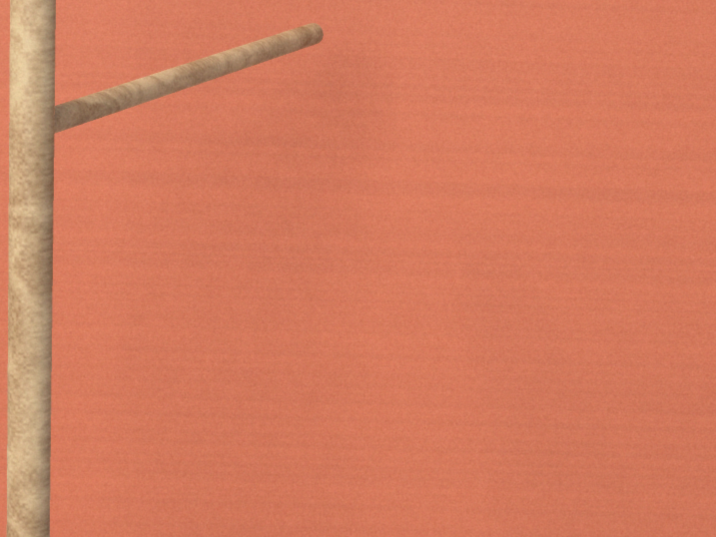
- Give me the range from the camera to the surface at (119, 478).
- approximately 0.84 meters
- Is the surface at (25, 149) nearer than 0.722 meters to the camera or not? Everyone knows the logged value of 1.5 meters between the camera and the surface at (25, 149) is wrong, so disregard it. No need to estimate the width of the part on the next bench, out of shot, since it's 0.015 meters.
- yes
